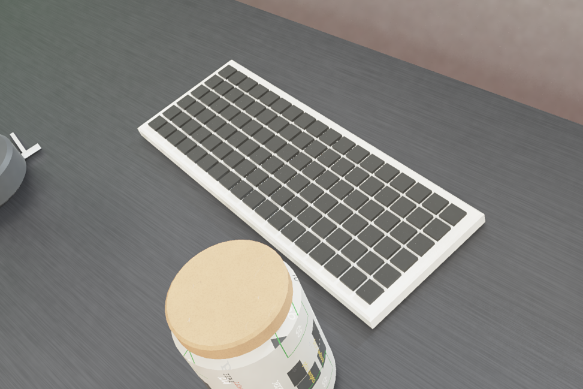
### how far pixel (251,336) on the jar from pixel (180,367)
I'd say 17 cm.

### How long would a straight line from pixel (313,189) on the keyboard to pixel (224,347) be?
Roughly 23.8 cm.

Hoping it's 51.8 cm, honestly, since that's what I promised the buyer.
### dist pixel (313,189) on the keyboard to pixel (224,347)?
Just about 23.8 cm.

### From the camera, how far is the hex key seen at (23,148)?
It's about 81.6 cm away.

